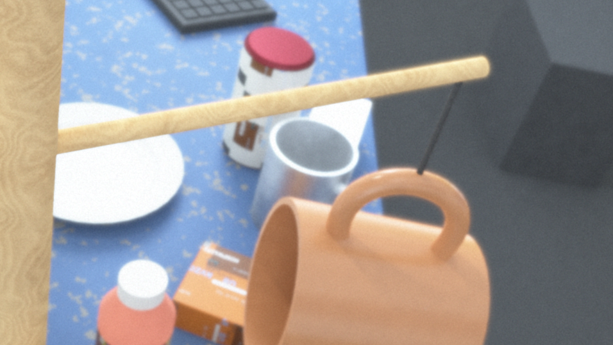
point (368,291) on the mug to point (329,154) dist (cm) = 43
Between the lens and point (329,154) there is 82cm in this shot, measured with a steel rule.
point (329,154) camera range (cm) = 82
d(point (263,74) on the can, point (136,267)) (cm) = 28
